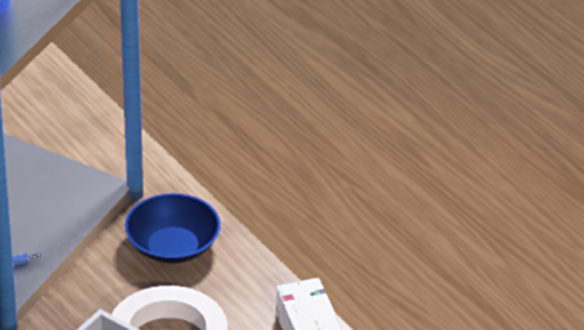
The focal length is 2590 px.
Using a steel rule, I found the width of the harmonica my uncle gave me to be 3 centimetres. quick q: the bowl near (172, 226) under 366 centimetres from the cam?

yes

